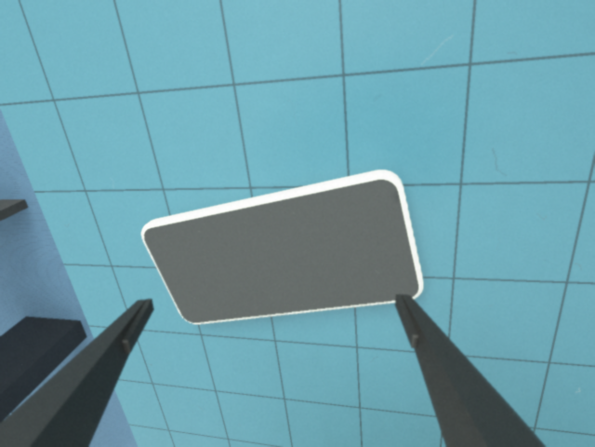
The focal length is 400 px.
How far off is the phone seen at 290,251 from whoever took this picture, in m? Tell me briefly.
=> About 0.217 m from the camera.
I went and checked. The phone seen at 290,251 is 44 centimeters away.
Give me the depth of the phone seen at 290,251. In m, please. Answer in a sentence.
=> The camera is 0.44 m from the phone seen at 290,251.
